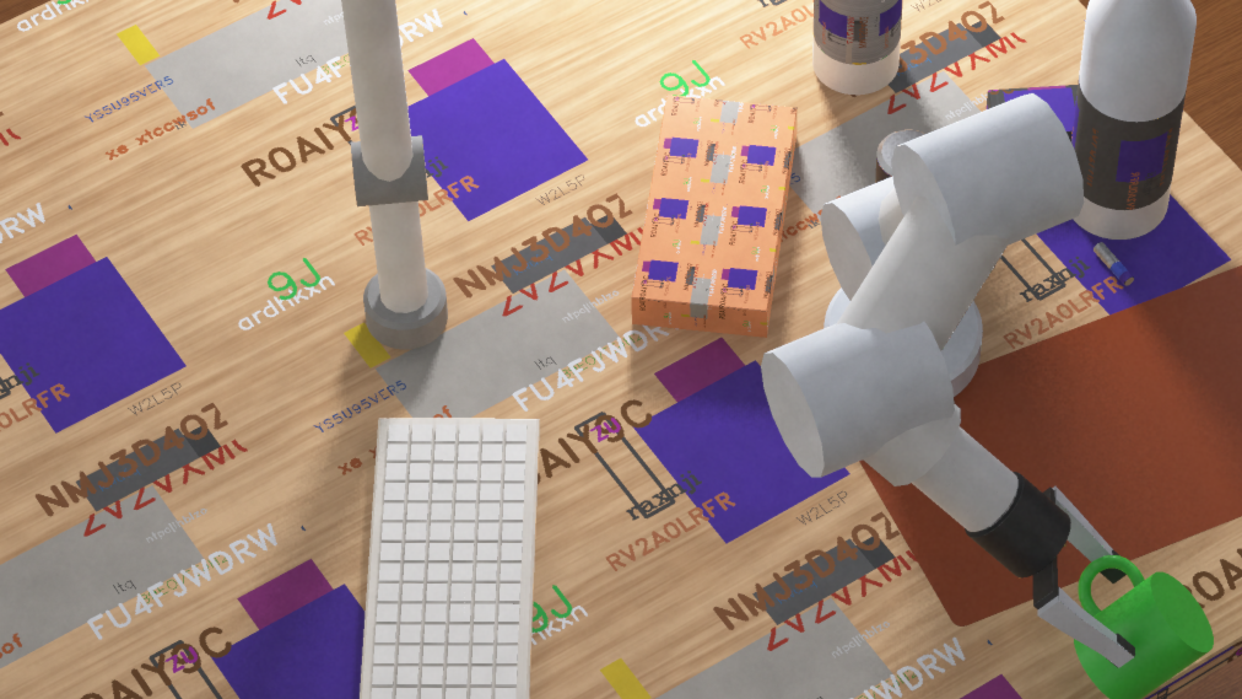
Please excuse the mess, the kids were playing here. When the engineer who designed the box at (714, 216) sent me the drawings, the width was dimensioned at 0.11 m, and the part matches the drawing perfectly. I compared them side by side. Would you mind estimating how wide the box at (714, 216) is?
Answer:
0.11 m wide.
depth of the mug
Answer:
2.67 m from the camera.
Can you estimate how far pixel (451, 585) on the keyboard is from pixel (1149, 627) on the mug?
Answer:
I get 0.53 m.
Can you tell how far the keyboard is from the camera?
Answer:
It's 2.79 m away.
